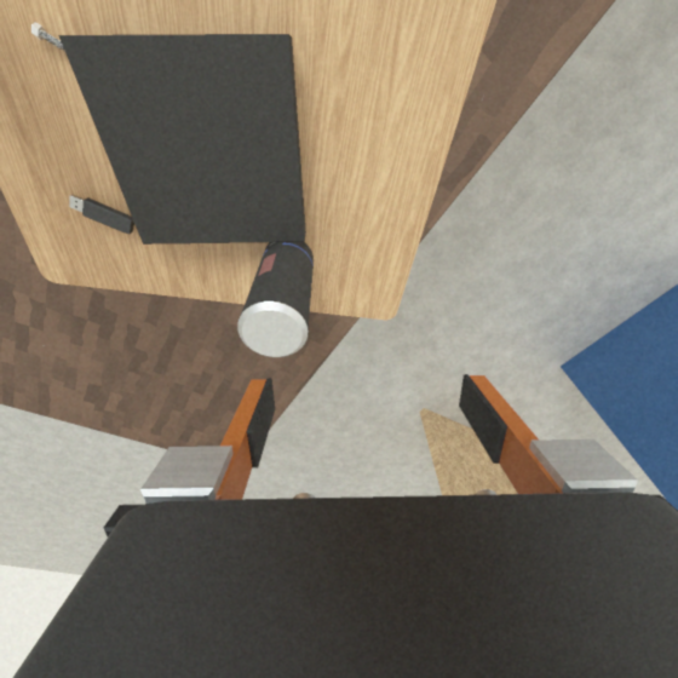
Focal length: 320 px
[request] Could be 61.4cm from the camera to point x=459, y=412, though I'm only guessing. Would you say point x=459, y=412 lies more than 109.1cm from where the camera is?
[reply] yep
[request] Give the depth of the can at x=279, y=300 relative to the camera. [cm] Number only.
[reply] 23.4
